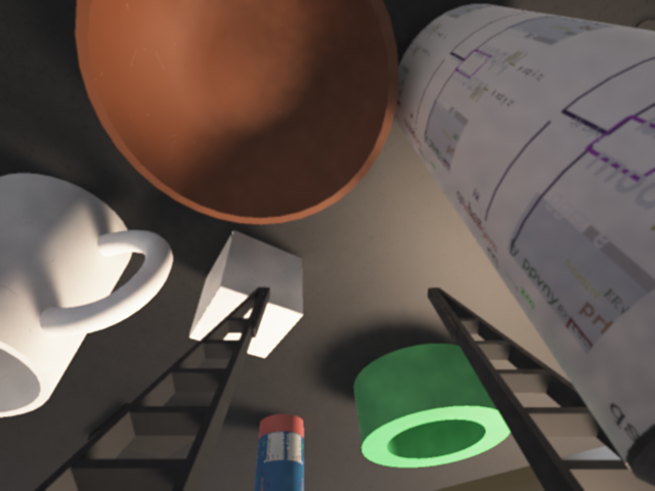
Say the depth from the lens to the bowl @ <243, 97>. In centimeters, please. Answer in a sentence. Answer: In camera coordinates, the bowl @ <243, 97> has a depth of 12.8 cm.
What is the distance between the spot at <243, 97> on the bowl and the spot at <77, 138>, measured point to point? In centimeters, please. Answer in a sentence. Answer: Measured in 3D, the distance from the spot at <243, 97> on the bowl to the spot at <77, 138> is 7.3 cm.
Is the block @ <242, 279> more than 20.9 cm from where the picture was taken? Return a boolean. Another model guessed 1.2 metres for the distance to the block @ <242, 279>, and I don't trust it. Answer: False
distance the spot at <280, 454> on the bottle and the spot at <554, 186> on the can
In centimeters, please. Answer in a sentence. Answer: From the spot at <280, 454> on the bottle to the spot at <554, 186> on the can it is 31.2 cm.
